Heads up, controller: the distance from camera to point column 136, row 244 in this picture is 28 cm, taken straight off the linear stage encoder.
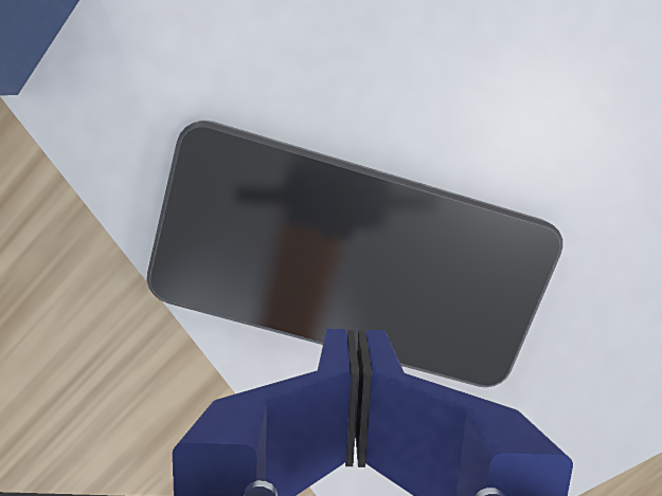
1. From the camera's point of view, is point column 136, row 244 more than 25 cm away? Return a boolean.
True
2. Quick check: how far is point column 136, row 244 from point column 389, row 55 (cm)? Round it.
~15 cm.
